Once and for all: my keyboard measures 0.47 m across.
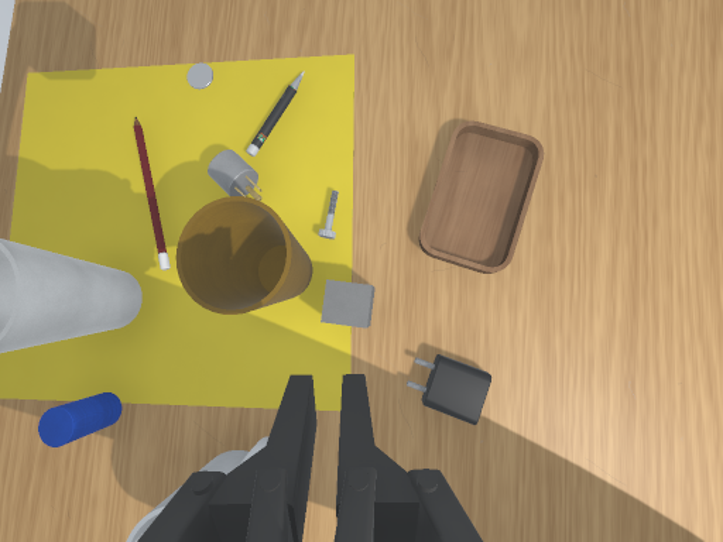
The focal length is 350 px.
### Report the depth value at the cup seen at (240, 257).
approximately 0.28 m

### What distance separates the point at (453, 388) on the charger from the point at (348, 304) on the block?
approximately 0.1 m

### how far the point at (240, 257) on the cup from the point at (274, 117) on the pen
approximately 0.13 m

